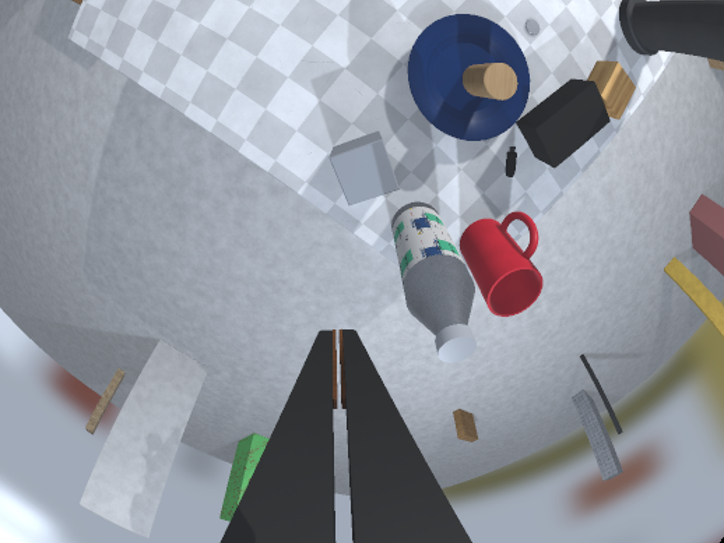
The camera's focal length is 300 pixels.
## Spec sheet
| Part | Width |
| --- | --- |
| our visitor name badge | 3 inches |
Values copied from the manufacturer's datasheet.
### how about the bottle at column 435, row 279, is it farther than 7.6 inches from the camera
yes

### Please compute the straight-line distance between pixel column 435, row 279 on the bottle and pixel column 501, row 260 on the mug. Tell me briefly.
roughly 4.3 inches

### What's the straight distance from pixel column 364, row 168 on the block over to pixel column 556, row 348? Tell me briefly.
It's about 85.9 inches.

